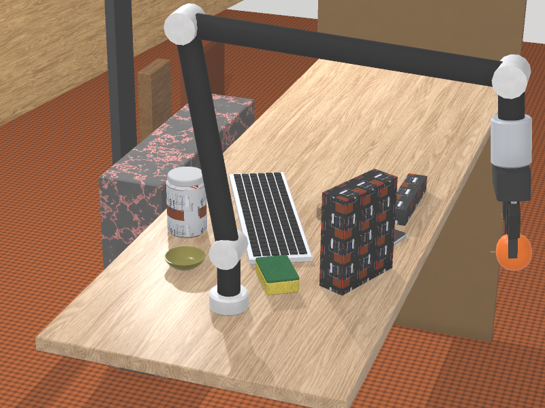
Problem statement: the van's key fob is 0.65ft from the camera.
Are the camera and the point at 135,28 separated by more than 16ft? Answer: yes
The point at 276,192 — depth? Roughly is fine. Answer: ~9ft
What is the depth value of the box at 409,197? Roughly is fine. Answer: ~9ft
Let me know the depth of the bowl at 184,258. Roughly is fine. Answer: ~8ft
